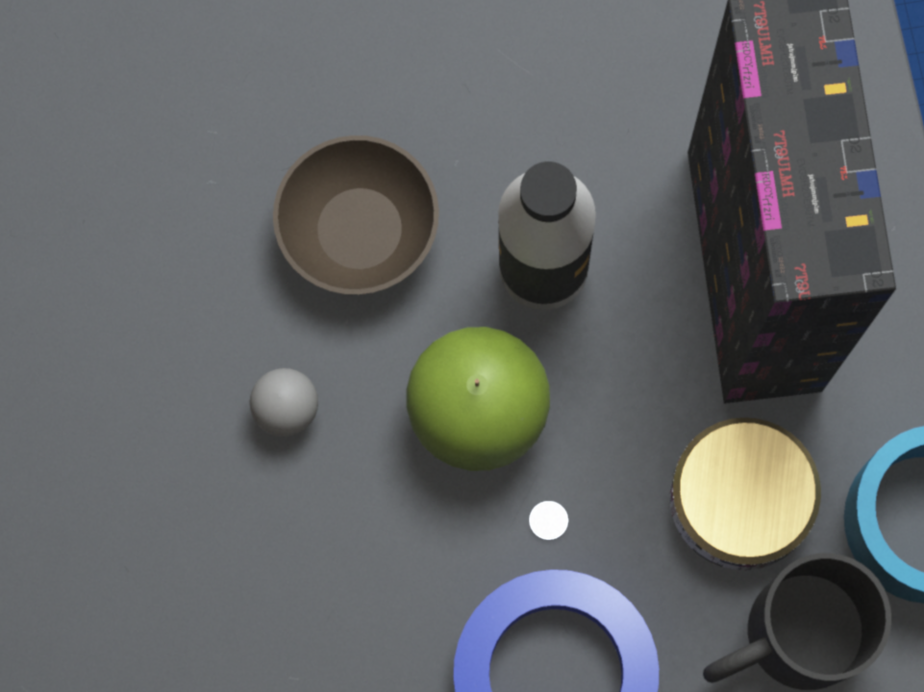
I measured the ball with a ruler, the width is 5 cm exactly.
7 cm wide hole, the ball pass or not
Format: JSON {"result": true}
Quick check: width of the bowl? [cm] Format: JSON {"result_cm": 12}
